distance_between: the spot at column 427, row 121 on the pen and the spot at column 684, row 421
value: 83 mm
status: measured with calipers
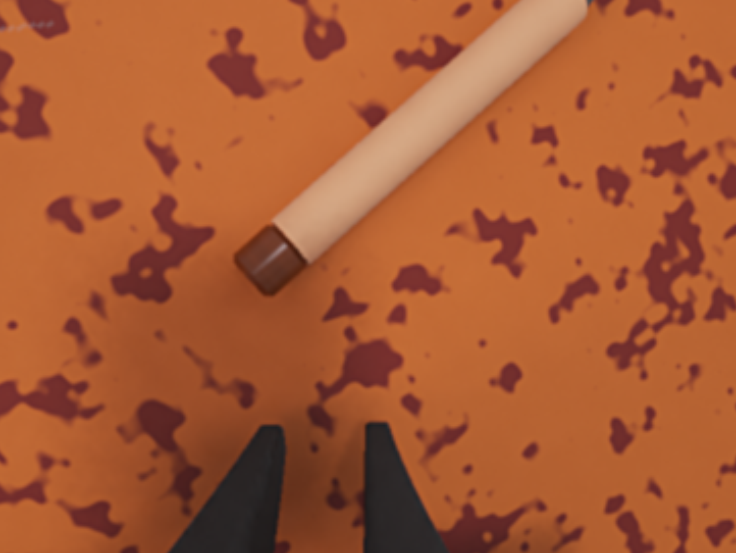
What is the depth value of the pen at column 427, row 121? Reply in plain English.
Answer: That's 105 mm.
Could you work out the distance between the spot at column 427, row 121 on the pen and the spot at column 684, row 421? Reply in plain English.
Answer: Straight line: 83 mm.
